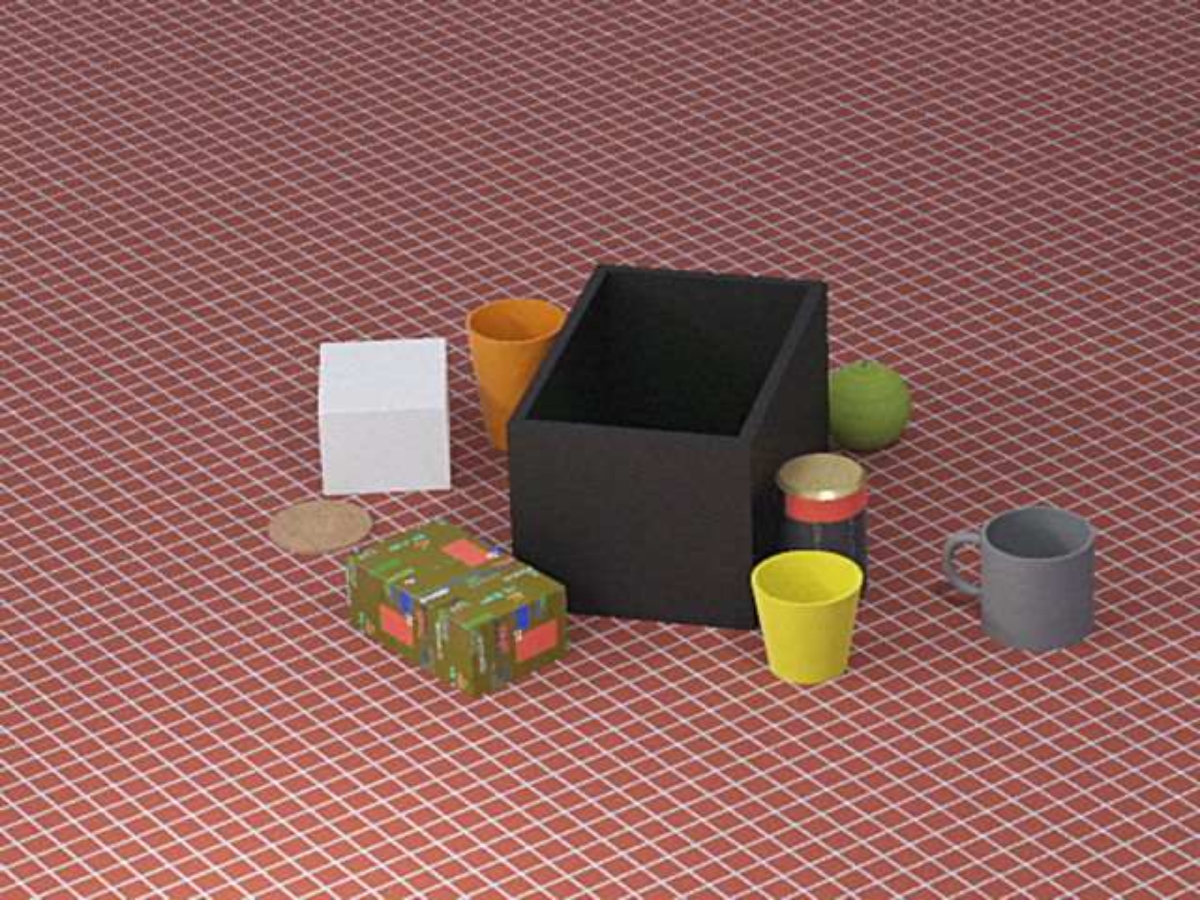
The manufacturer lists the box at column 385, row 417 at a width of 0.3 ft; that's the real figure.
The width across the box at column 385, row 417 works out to 0.3 ft.
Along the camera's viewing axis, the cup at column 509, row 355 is 11.4 ft out.
